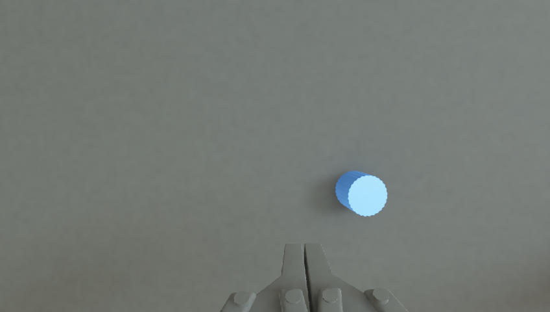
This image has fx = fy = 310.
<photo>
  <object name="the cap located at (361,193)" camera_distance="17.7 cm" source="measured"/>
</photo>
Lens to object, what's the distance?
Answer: 17.7 cm
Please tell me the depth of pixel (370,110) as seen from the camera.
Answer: 19.7 cm
